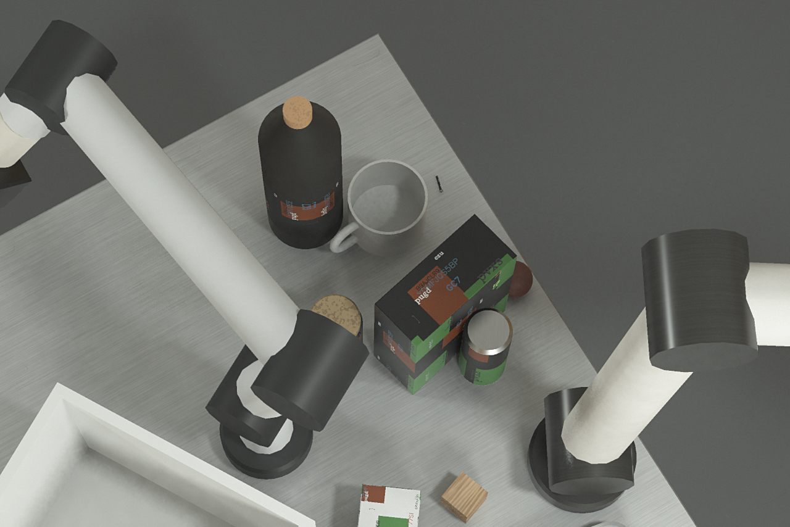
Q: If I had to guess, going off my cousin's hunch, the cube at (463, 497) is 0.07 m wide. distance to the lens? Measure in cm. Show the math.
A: Real span: about 3.9 cm
Endpoints: (450, 485), (477, 508)
Span in the image = sqrt((477 - 450)^2 + (508 - 485)^2) = 35 px
Focal length: about 2030 px
Depth = focal length * real span / span in the image = 2030 * 3.9 / 35 = 226.2 cm
